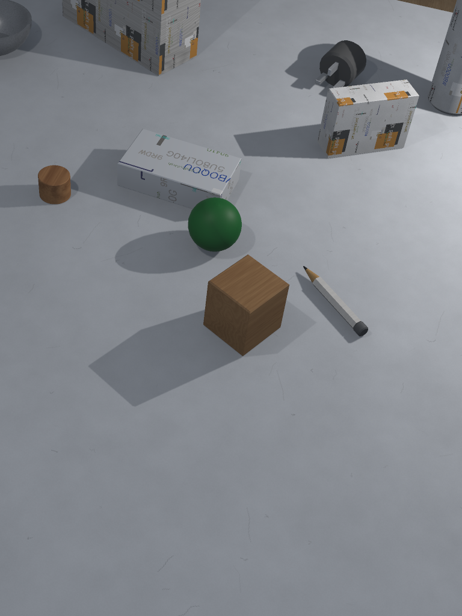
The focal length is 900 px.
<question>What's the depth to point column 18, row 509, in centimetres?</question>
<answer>About 62.8 centimeters.</answer>
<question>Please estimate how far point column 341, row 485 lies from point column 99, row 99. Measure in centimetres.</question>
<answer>About 50.9 centimeters.</answer>
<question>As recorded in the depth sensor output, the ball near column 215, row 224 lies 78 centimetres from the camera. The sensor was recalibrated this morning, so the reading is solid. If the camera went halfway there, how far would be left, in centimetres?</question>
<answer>39 centimeters.</answer>
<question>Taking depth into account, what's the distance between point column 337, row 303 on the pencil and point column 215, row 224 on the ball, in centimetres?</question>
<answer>About 12.6 centimeters.</answer>
